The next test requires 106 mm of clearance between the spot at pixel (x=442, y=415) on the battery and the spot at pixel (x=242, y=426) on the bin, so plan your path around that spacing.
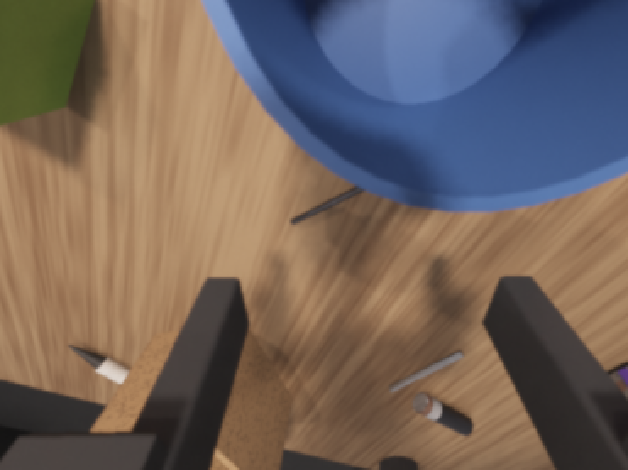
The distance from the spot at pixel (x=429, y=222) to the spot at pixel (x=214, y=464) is 227 mm.
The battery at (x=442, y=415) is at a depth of 216 mm.
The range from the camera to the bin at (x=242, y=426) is 178 mm.
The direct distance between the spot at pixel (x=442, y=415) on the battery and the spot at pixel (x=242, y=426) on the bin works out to 139 mm.
